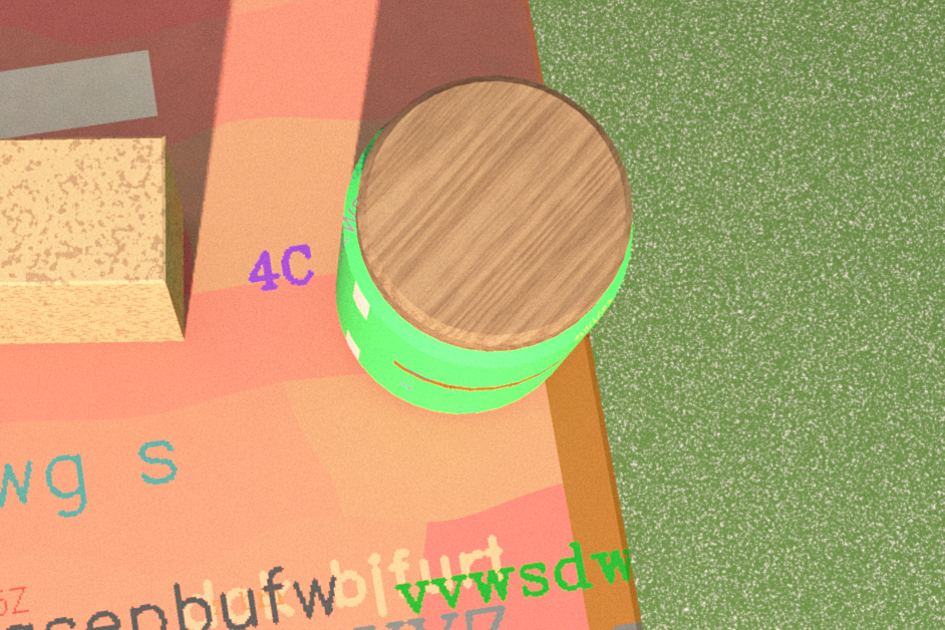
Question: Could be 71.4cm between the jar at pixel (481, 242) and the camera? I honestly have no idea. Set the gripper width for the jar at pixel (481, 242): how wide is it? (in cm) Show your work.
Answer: Depth ≈ 51.3 cm
Endpoints: (342, 229), (627, 261)
Span in pixels = √((627 − 342)² + (261 − 229)²) = 287 px
Focal length ≈ 2190 px
Actual span = depth × span in pixels / focal length = 51.3 × 287 / 2190 = 6.7 cm
